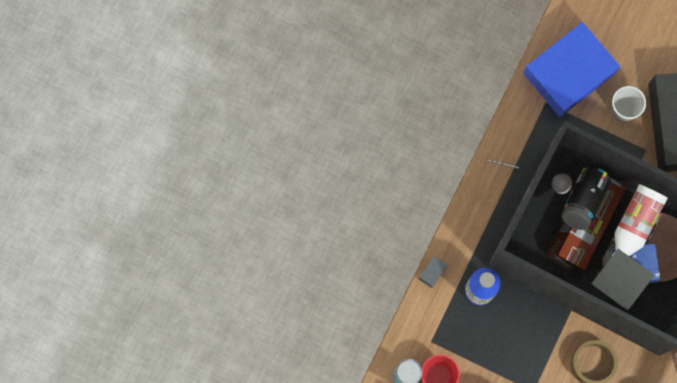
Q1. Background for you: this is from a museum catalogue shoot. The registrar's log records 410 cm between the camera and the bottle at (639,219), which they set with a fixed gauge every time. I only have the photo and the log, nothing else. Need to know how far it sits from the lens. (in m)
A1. 4.1

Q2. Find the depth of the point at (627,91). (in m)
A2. 4.32

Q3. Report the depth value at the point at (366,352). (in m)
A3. 5.25

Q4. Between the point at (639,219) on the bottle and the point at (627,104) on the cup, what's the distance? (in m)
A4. 0.4

